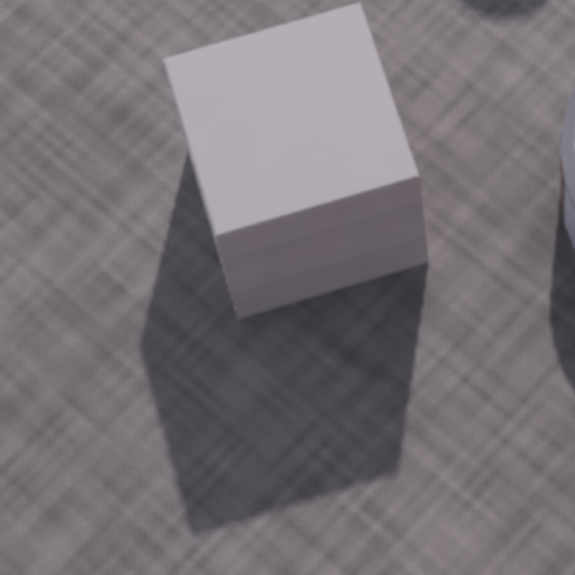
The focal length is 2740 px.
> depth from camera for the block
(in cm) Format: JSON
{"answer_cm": 69.7}
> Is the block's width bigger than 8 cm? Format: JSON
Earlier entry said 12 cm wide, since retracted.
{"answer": false}
